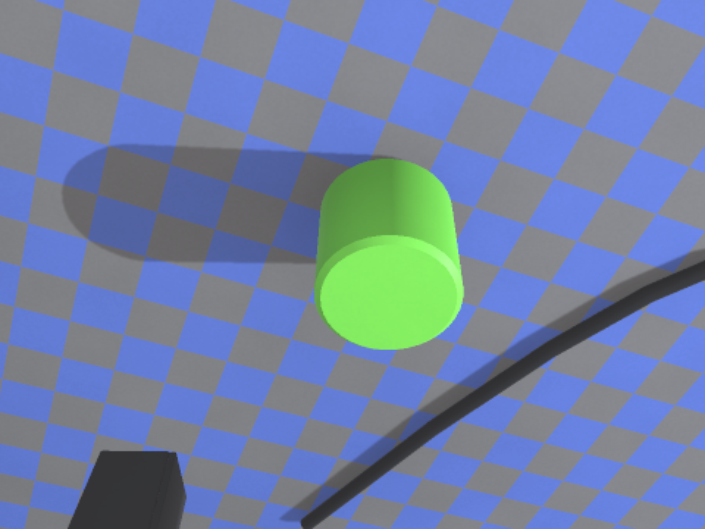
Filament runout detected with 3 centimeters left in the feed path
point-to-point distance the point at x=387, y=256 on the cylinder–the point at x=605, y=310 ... 7 centimeters
